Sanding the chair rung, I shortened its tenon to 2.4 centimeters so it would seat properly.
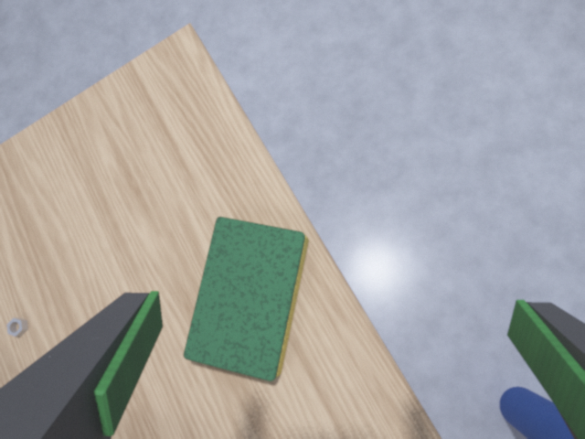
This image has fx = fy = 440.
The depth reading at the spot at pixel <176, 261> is 34.4 centimeters.
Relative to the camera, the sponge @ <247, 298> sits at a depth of 30.3 centimeters.
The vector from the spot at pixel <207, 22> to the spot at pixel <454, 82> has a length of 75.8 centimeters.
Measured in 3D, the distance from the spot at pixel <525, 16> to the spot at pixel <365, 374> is 124.3 centimeters.
